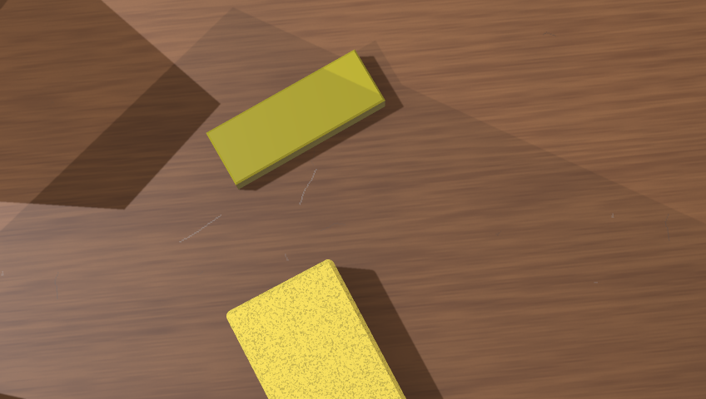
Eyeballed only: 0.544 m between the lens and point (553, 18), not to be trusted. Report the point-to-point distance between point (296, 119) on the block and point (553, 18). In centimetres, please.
My estimate is 14.1 cm.
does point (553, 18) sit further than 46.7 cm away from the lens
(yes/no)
yes
